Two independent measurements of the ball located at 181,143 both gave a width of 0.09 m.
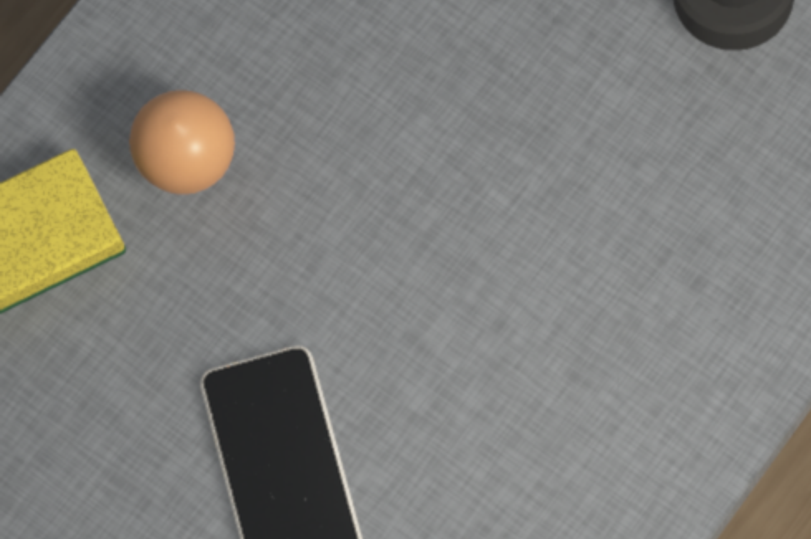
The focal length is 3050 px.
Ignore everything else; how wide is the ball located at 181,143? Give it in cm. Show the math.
Physical span = 9.0 cm (given)
So the width is 9.0 cm.
